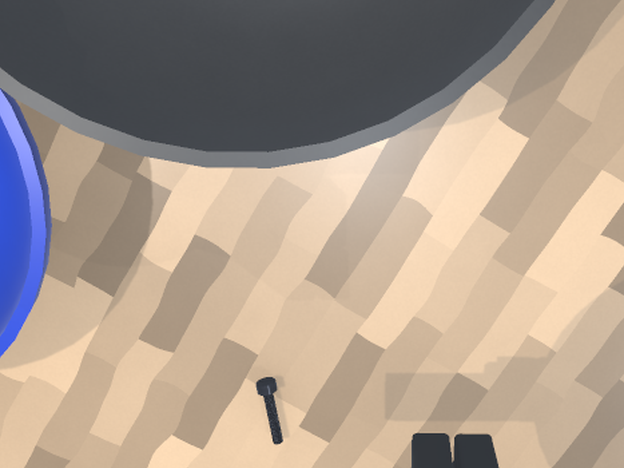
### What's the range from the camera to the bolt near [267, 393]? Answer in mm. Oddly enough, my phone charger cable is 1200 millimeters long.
187

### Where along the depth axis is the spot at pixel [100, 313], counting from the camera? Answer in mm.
192

